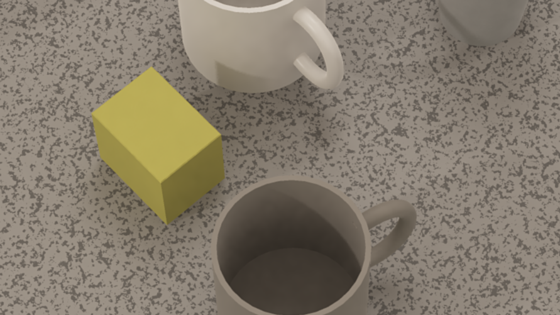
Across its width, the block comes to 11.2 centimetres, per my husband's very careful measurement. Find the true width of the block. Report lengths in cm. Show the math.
Real span = 11.2 cm (given)
Answer: 11.2 cm
